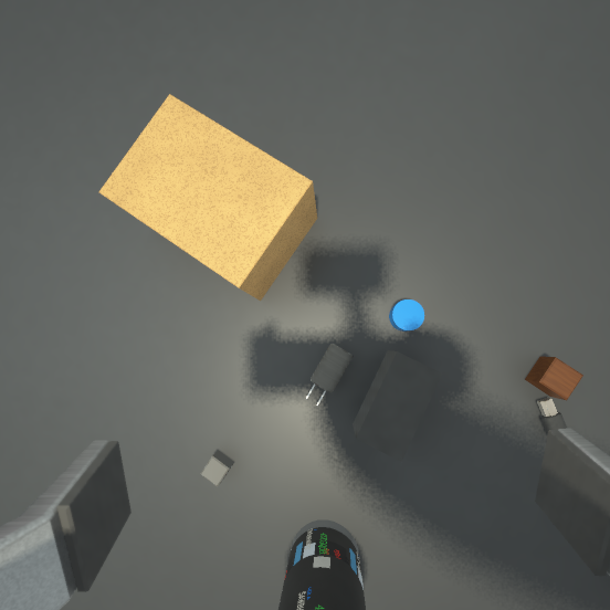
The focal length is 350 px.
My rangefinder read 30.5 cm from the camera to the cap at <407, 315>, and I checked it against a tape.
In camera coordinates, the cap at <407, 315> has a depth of 30.5 cm.
